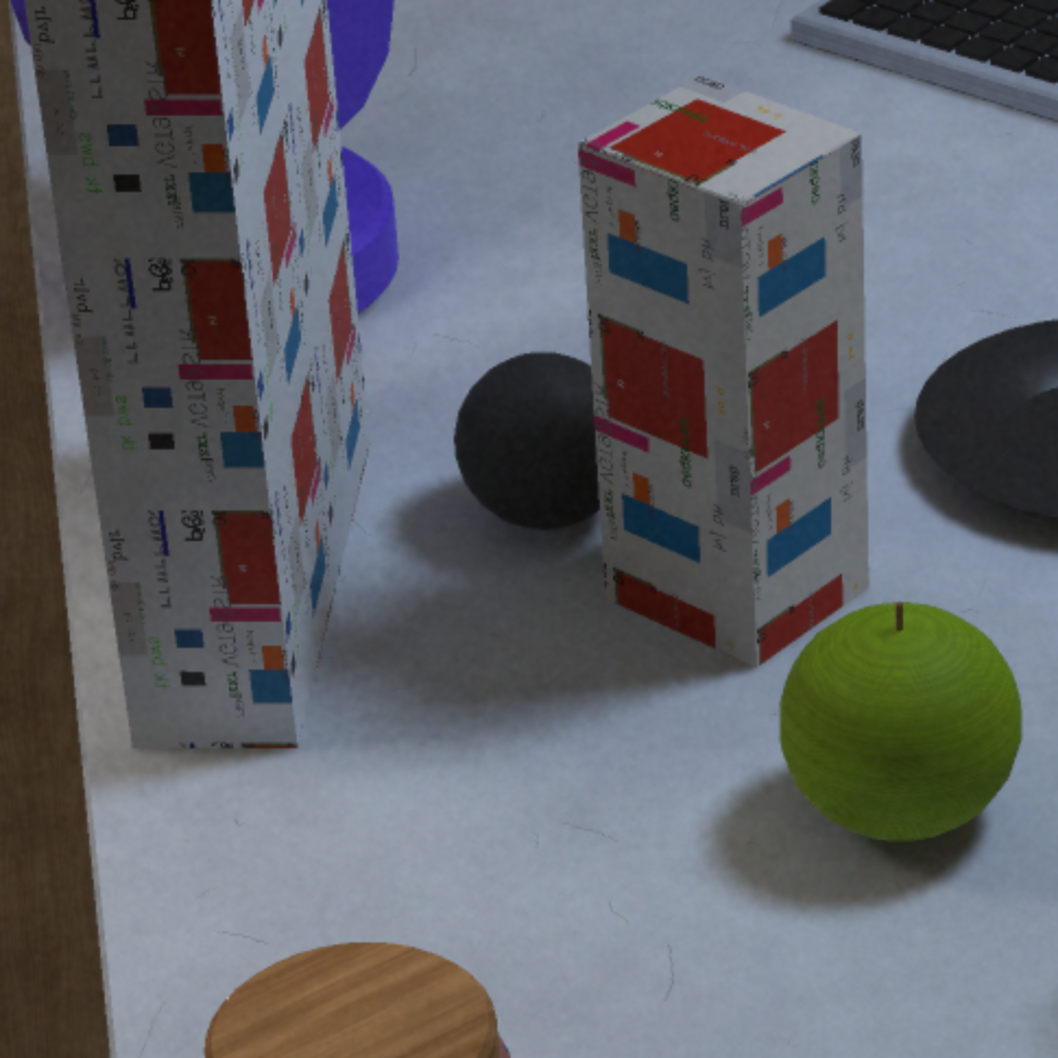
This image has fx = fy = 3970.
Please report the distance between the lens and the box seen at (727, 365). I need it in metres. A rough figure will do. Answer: 1.4 m
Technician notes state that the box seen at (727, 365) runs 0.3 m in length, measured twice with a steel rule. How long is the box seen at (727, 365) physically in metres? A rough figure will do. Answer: 0.3 m
